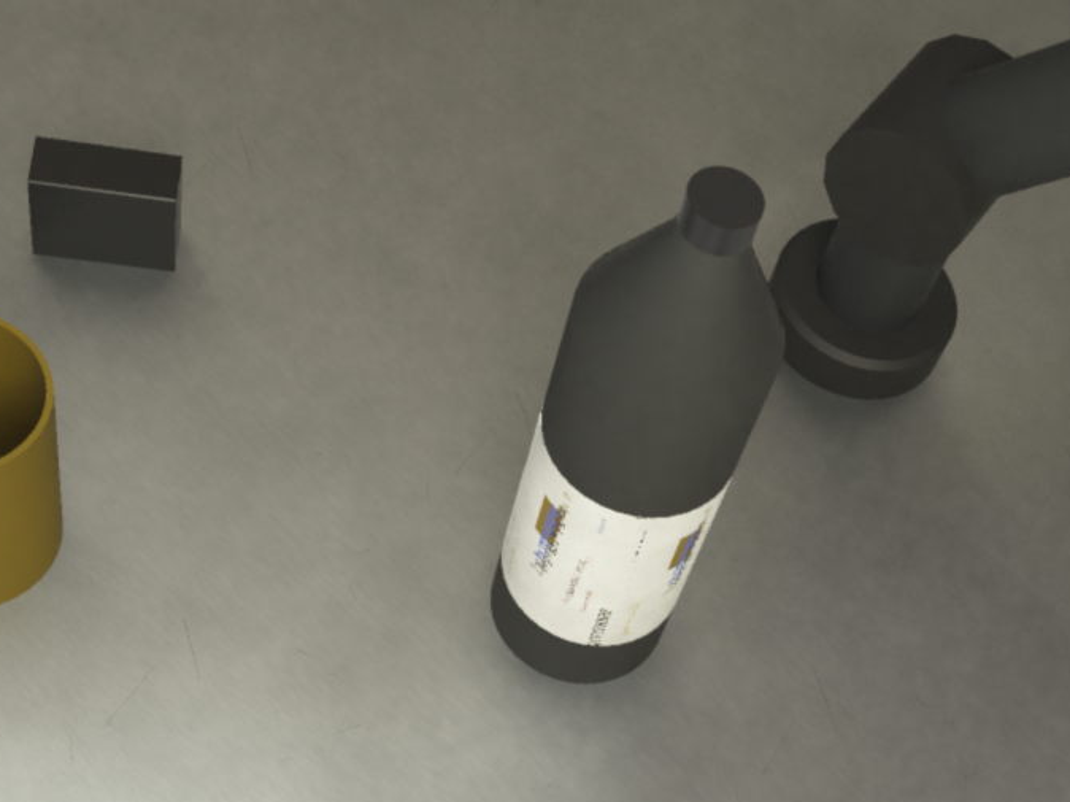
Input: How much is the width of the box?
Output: 7.2 centimetres
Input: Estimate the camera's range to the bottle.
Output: 82.5 centimetres
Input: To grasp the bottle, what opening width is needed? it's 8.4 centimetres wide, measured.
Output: 8.4 centimetres
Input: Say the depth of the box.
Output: 101.9 centimetres
